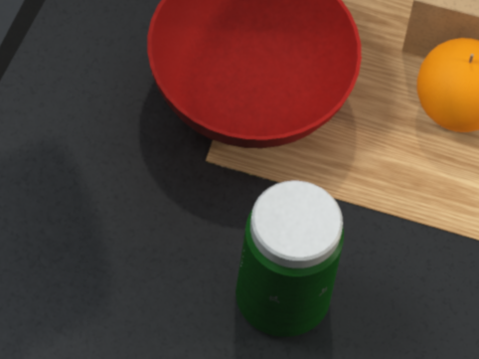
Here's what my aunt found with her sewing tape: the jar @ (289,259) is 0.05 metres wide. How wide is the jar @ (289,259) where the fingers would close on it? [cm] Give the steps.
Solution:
Physical size: about 5.0 cm (as stated)
No estimate is needed, so the answer is 5.0 cm.
